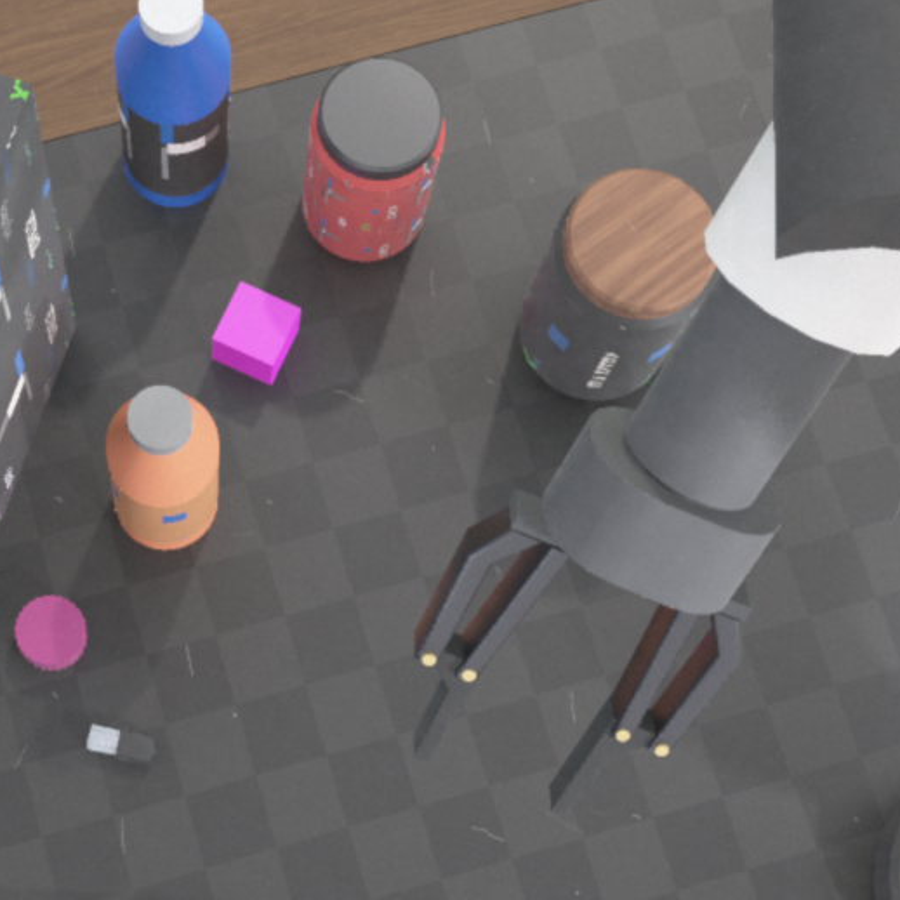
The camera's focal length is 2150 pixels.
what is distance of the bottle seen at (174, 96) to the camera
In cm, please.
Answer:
104.8 cm
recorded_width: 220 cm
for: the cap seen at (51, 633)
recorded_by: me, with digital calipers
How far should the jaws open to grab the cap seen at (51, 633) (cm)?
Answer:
I think there's been a mix-up: it looks like 3.5 cm, not 220 cm.
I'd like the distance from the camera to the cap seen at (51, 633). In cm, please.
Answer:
109 cm
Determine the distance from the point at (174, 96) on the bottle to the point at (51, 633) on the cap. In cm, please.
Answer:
27.8 cm
